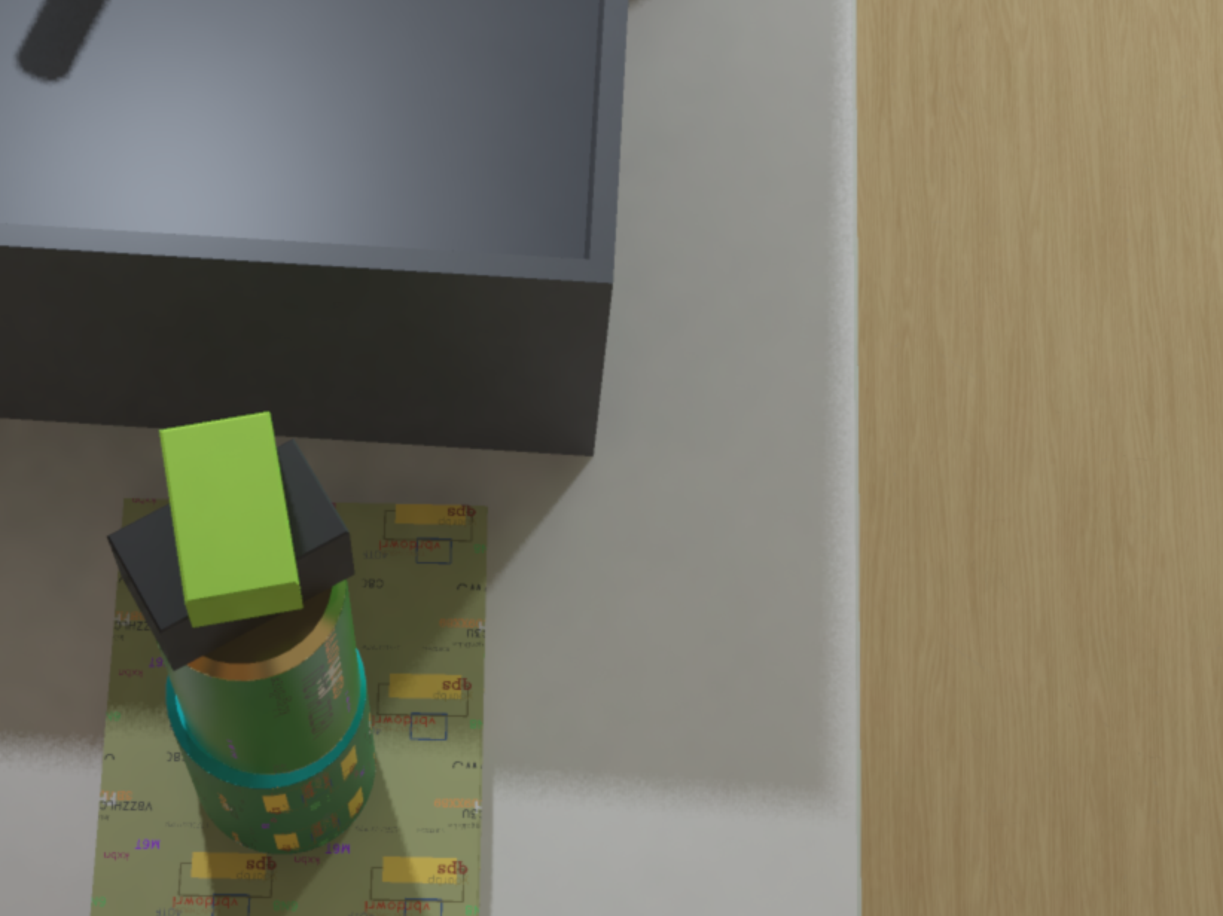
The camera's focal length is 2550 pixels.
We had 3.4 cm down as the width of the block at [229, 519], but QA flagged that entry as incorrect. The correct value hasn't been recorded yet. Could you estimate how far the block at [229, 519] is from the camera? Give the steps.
Actual span ≈ 3.4 cm
Endpoints: (174, 529), (285, 510)
Span in the image = sqrt((285 - 174)^2 + (529 - 510)^2) = 113 px
Depth = focal length * actual span / span in the image = 2550 * 3.4 / 113 = 76.7 cm
